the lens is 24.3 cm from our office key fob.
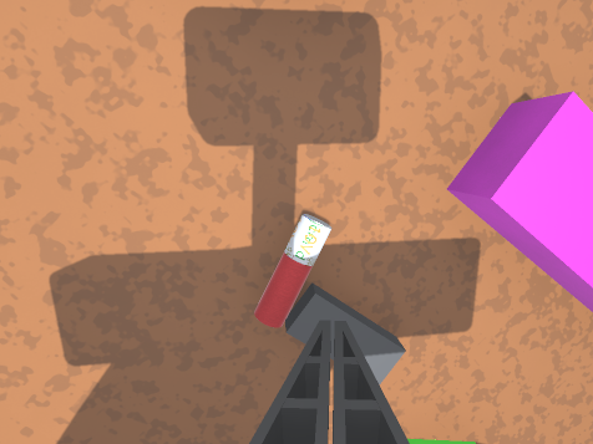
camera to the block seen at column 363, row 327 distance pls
15.2 cm
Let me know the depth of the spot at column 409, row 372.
17.3 cm
